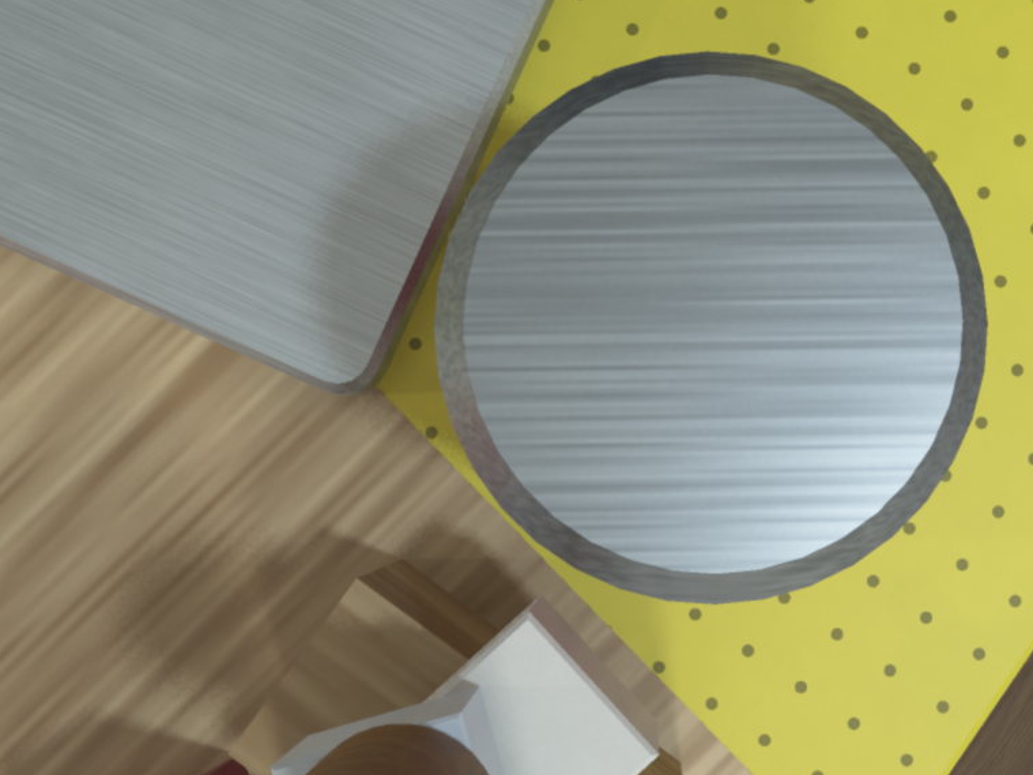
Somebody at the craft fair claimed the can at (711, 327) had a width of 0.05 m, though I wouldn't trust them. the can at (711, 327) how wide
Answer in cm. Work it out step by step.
Distance: about 15.0 cm
Endpoints: (516, 132), (906, 522)
Span in the image = sqrt((906 - 516)^2 + (522 - 132)^2) = 552 px
Focal length: about 1270 px
Actual span = distance * span in the image / focal length = 15.0 * 552 / 1270 = 6.5 cm
